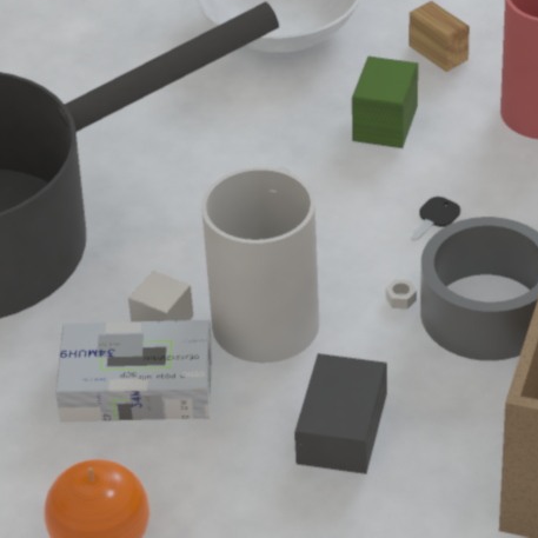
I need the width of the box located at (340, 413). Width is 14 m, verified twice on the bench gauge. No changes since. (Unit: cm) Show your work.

14 m can't be right, so I'll go by the picture.
Distance ≈ 136.6 cm
Endpoints: (303, 403), (379, 423)
Apparent size = √((379 - 303)² + (423 - 403)²) = 79 px
Focal length ≈ 2100 px
Real size = distance × apparent size / focal length = 136.6 × 79 / 2100 = 5.1 cm
